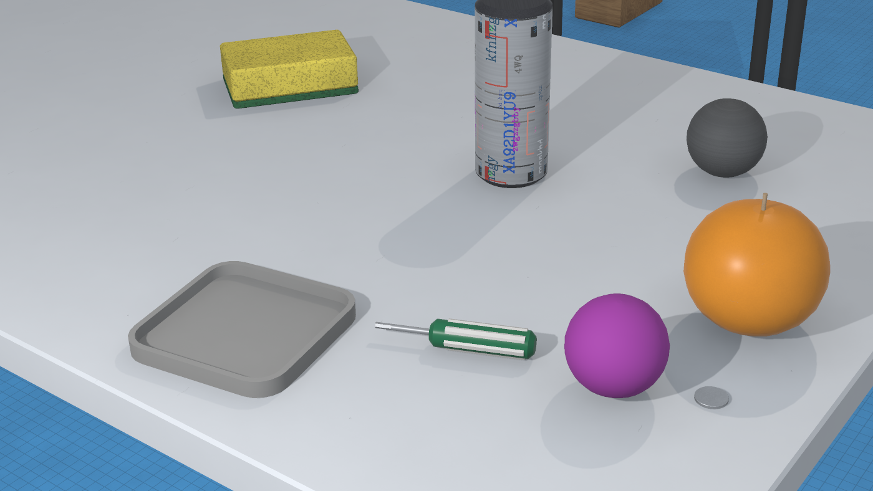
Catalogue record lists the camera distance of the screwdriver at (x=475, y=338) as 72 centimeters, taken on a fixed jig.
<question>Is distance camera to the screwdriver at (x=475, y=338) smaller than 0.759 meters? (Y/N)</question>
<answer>Y</answer>
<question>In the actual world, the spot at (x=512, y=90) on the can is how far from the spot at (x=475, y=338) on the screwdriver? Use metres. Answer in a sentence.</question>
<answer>It comes to 0.216 meters.</answer>
